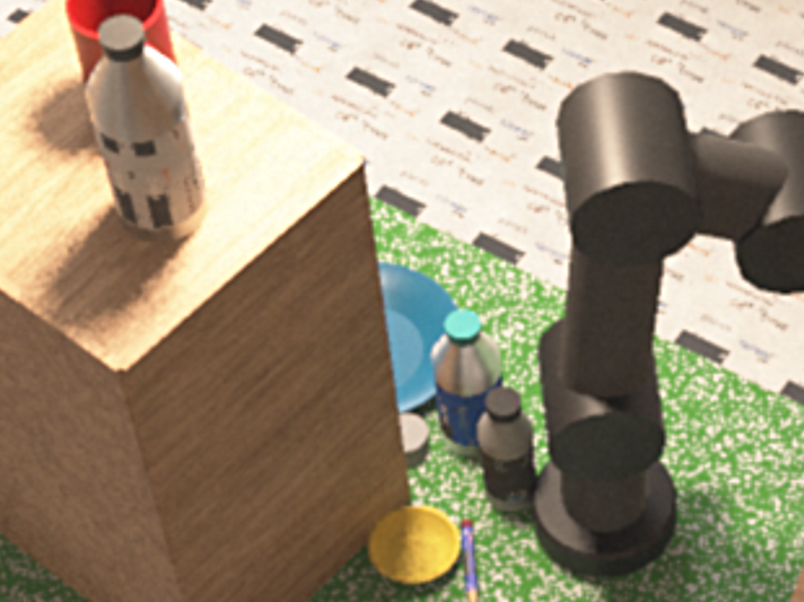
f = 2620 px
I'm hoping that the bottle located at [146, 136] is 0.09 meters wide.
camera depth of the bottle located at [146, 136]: 1.79 meters
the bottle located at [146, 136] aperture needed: 0.06 meters
